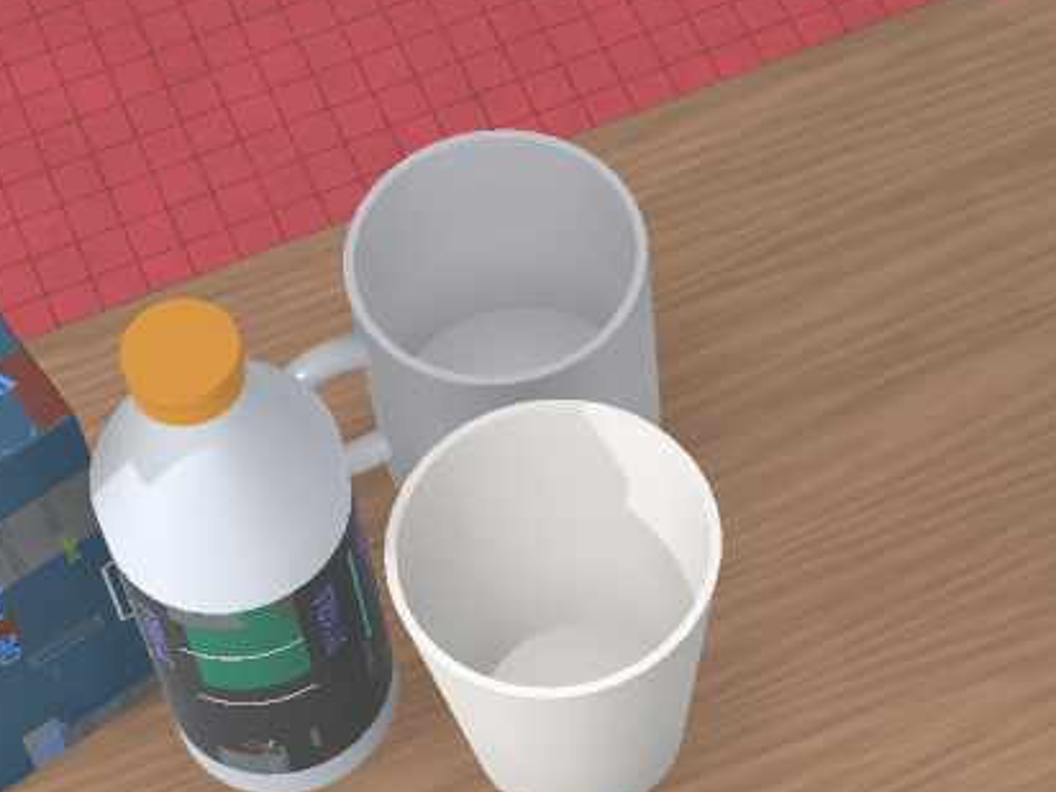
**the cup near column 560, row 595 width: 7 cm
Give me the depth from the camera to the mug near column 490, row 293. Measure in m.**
0.841 metres.

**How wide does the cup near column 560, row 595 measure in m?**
0.07 metres.

